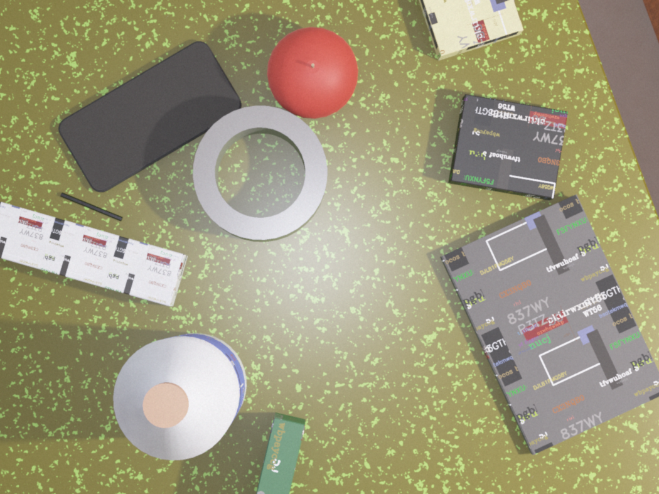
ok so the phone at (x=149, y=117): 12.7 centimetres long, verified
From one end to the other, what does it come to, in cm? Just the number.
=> 12.7
